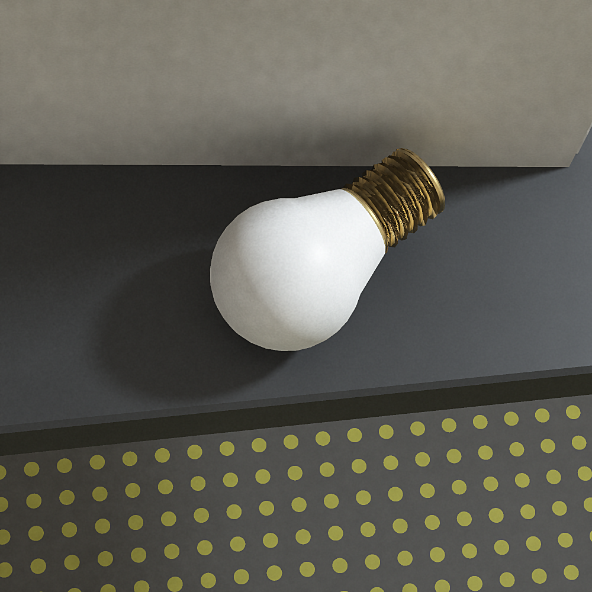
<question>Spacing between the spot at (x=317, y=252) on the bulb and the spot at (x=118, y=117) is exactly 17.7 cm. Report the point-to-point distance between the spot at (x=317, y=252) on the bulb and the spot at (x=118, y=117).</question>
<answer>17.7 cm</answer>
